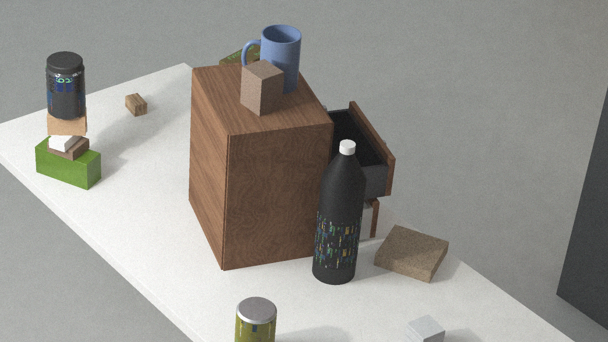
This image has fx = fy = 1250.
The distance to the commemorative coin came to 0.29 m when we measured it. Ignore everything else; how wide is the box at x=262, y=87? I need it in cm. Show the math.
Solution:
Distance ≈ 237.8 cm
Edge pixels: (241, 86), (283, 88)
Size in the image = √((283 - 241)² + (88 - 86)²) = 42 px
True size = distance × size in the image / focal length = 237.8 × 42 / 1250 = 8.0 cm
